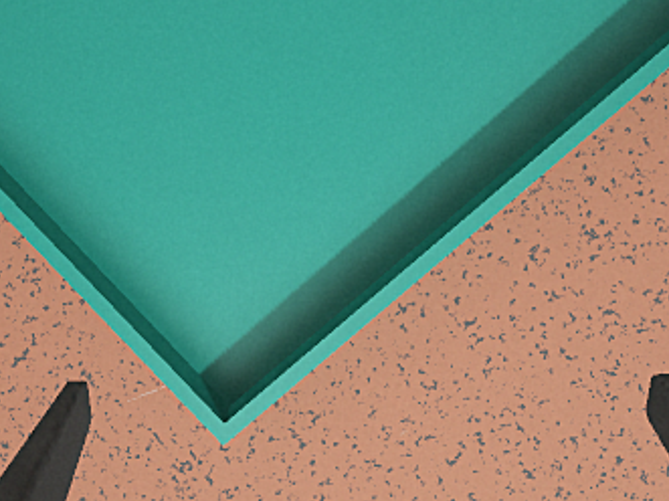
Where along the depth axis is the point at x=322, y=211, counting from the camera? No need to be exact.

35 cm

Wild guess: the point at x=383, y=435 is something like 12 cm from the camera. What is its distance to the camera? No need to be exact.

37 cm

